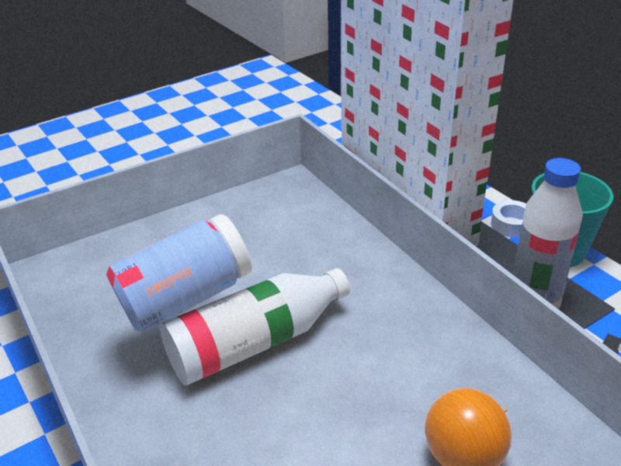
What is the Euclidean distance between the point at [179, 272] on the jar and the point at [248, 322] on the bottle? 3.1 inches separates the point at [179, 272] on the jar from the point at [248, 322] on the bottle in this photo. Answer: 3.1 inches
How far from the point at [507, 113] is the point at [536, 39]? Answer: 26.4 inches
